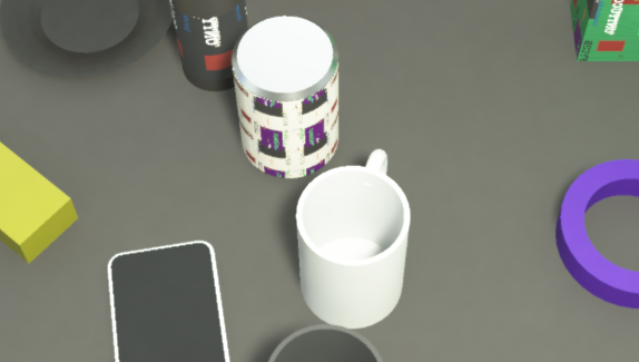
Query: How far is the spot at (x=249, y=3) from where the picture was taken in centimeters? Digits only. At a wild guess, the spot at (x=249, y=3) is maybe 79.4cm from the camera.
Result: 96.5
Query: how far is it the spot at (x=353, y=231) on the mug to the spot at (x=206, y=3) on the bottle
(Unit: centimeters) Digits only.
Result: 19.4
